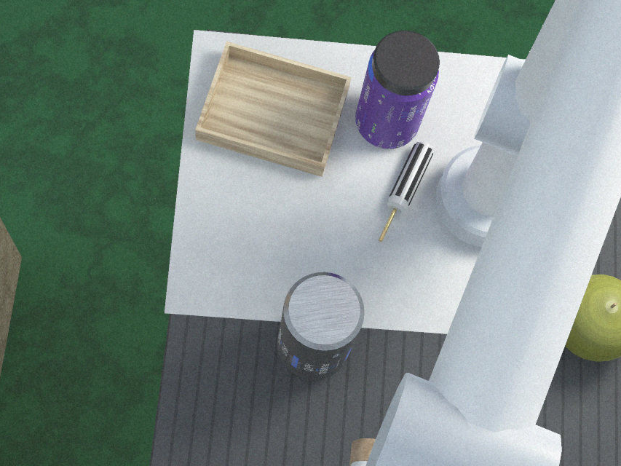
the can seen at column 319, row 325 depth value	0.905 metres
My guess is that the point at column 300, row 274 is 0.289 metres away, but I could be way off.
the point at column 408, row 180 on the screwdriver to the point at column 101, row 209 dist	1.022 metres
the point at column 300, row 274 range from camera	1.046 metres
